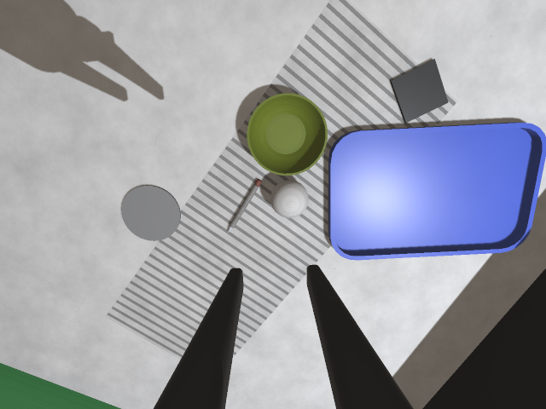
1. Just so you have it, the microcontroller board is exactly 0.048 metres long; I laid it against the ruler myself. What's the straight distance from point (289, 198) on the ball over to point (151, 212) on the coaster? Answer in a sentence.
It comes to 0.224 metres.
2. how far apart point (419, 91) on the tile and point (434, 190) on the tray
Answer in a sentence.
My estimate is 0.153 metres.
